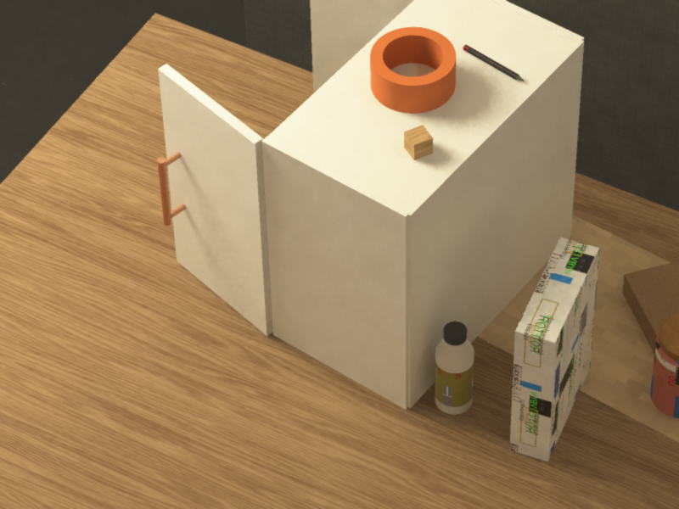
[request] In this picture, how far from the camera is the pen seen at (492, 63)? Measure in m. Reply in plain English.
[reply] The camera is 3.29 meters from the pen seen at (492, 63).
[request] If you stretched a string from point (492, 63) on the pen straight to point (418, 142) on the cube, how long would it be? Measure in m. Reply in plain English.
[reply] Roughly 0.19 meters in a straight line.
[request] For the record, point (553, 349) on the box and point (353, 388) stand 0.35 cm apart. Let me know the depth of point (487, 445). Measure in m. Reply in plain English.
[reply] 3.35 meters from the camera.
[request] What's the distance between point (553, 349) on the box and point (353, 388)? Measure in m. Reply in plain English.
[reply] 0.35 cm can't be right. It looks like about 0.35 meters.
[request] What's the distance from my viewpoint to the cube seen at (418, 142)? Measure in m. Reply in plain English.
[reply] 3.17 meters or so.
